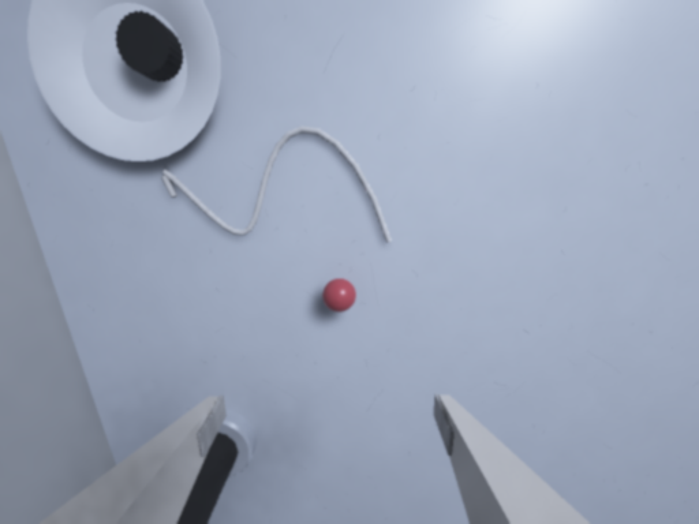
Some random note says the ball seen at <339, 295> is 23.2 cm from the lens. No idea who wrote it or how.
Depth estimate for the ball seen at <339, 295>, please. About 30.7 cm.
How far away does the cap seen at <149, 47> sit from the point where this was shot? The cap seen at <149, 47> sits about 27.3 cm away.
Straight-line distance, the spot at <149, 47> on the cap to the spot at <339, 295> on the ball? That's roughly 29.4 cm.
